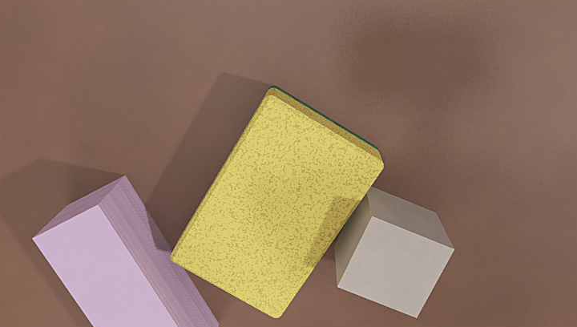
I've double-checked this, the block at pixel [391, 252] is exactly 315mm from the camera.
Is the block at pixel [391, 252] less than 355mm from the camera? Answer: yes
